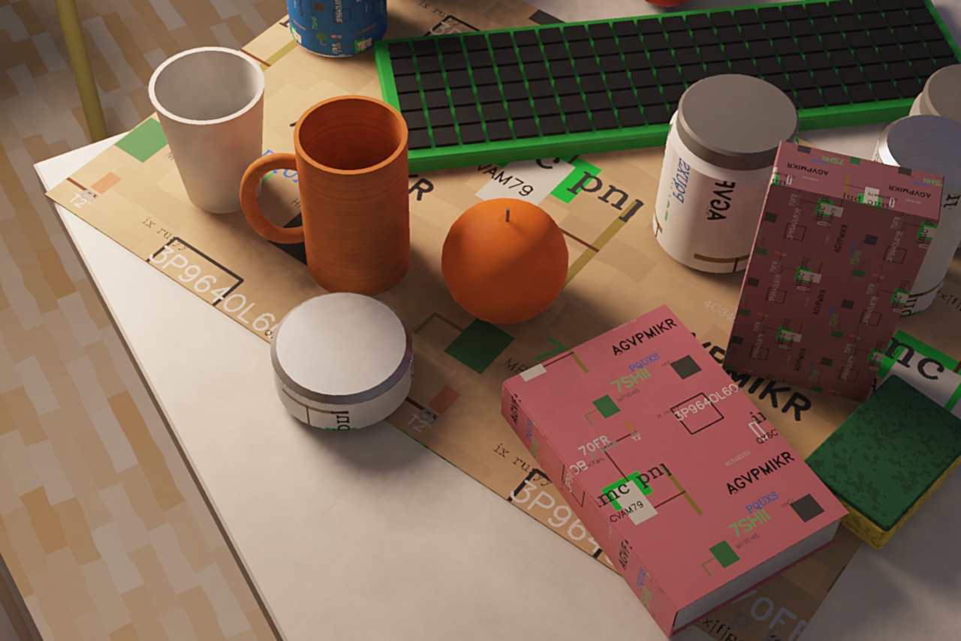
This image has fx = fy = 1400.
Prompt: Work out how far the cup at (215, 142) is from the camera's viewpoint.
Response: 879 millimeters

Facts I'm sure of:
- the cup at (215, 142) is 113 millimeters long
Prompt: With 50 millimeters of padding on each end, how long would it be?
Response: 213 millimeters

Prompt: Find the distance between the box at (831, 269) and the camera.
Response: 812 millimeters

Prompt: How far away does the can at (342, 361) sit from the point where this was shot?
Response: 859 millimeters

